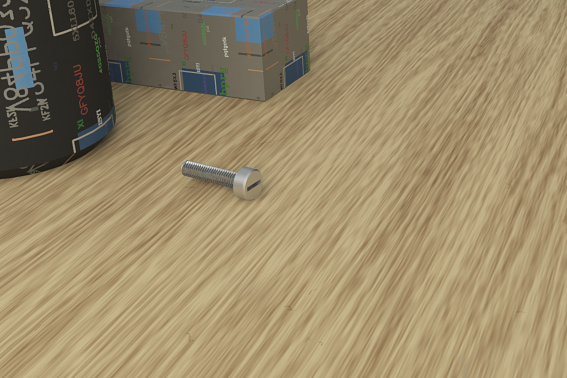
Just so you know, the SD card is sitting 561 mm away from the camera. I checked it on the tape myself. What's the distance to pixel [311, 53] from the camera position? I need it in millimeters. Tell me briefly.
457 mm or so.

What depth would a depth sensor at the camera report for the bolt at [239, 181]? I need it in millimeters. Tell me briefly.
Somewhere near 299 mm.

